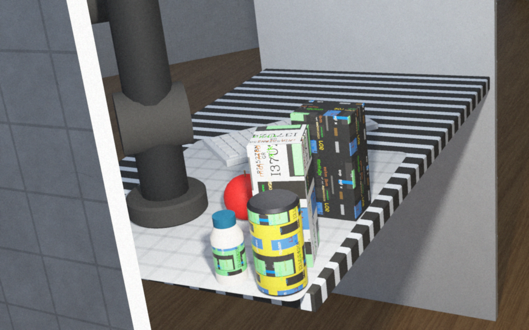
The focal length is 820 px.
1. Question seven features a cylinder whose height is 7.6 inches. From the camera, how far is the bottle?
Roughly 40.9 inches.
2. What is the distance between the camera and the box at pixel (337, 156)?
Roughly 45.6 inches.
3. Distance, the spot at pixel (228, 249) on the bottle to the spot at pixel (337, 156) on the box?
Roughly 8.9 inches.
